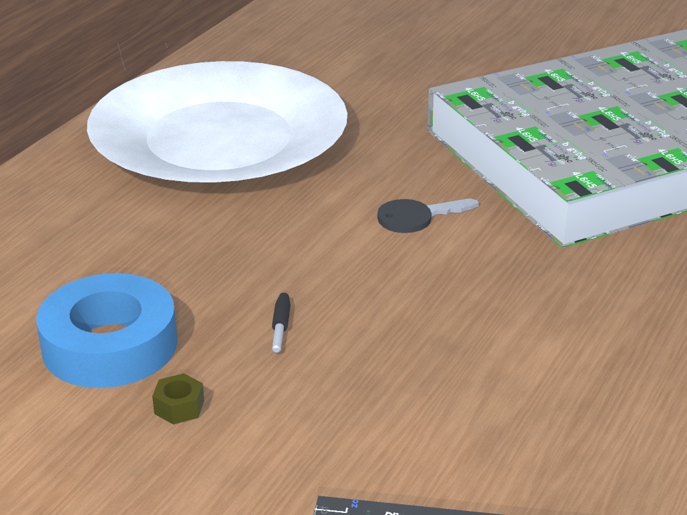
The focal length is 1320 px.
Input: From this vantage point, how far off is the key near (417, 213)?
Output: 68.9 cm.
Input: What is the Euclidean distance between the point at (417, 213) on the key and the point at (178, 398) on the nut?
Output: 18.3 cm.
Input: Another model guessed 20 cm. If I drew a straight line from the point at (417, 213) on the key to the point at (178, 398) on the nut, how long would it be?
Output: 18.3 cm.
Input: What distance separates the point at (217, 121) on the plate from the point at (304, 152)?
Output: 7.6 cm.
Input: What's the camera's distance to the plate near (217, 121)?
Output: 77.5 cm.
